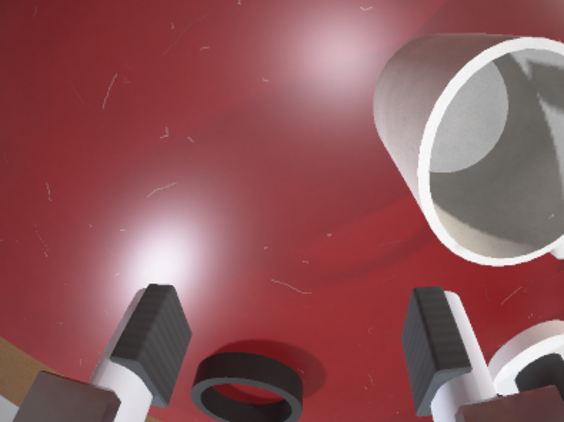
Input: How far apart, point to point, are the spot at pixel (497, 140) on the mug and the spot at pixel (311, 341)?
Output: 177 millimetres
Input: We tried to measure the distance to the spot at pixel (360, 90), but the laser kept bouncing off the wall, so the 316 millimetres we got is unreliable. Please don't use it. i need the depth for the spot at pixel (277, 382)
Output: Roughly 223 millimetres.
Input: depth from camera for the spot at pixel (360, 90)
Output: I'd say 142 millimetres.
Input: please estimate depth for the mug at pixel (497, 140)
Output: Approximately 140 millimetres.
